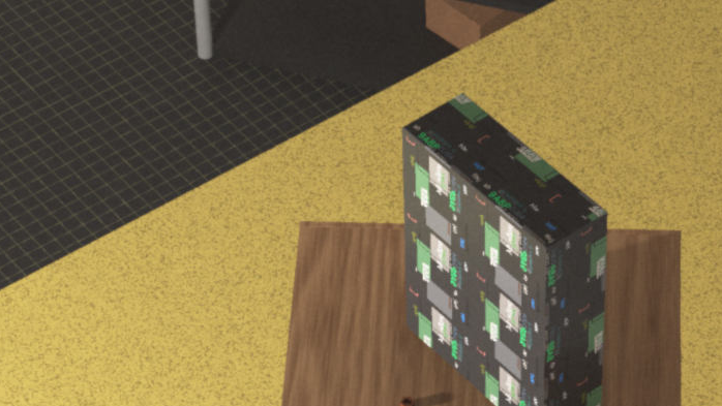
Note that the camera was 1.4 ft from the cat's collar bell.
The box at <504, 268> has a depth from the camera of 8.4 ft.
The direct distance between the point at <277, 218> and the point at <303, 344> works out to 2.9 ft.
